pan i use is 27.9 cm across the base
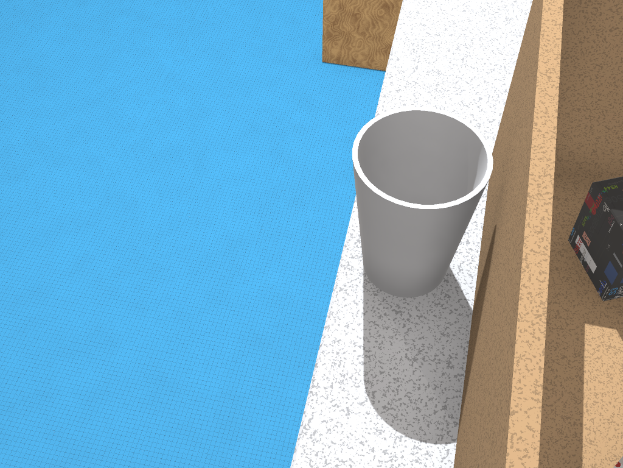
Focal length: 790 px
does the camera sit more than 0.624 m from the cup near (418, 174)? nope
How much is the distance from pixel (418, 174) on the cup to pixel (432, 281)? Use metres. 0.067 m
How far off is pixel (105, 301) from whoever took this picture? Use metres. 1.586 m
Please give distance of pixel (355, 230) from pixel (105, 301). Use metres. 1.153 m
